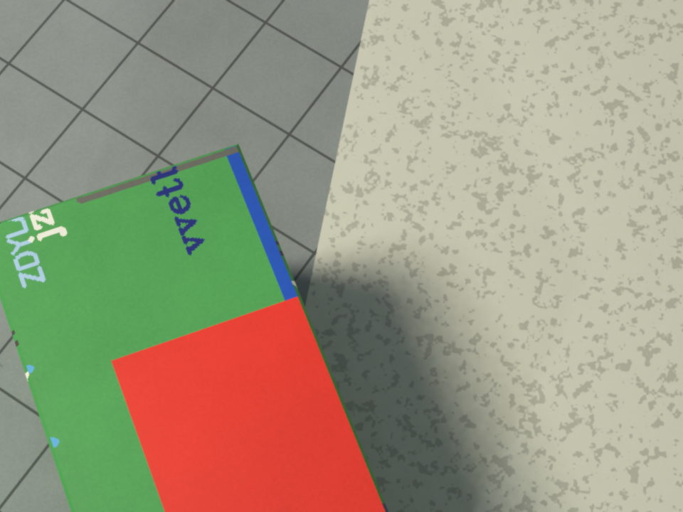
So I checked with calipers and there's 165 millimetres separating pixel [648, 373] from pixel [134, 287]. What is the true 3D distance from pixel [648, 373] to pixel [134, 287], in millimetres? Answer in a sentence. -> The straight-line distance between pixel [648, 373] and pixel [134, 287] is 165 mm.
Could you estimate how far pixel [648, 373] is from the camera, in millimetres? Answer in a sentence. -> Seen from the camera, pixel [648, 373] lies at a depth of 524 mm.
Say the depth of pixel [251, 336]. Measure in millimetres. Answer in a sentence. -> The range from the camera to pixel [251, 336] is 439 mm.
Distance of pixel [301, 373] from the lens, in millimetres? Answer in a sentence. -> Seen from the camera, pixel [301, 373] lies at a depth of 435 mm.
